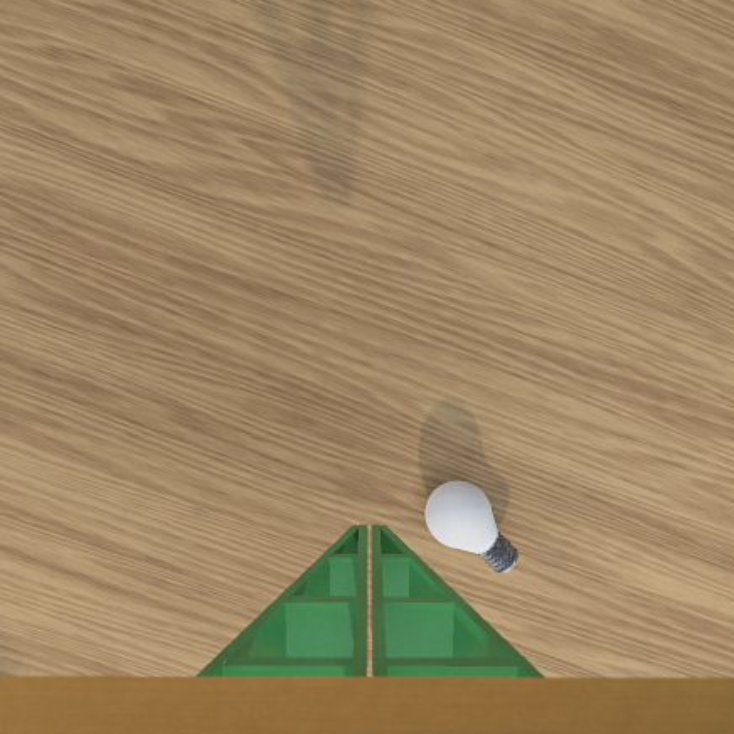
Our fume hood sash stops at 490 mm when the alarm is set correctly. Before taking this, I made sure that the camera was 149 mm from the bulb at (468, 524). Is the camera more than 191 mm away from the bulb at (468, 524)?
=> No
